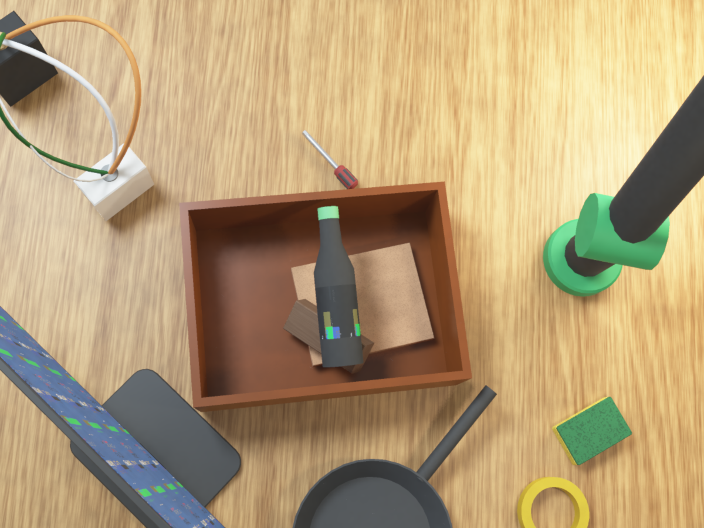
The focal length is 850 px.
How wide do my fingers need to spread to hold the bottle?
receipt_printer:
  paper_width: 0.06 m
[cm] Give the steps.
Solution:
Distance from the camera ≈ 122.8 cm
Opposite edges: (315, 288), (355, 284)
Size in pixels = √((355 - 315)² + (288 - 284)²) = 40 px
Actual size = distance from the camera × size in pixels / focal length = 122.8 × 40 / 850 = 5.8 cm
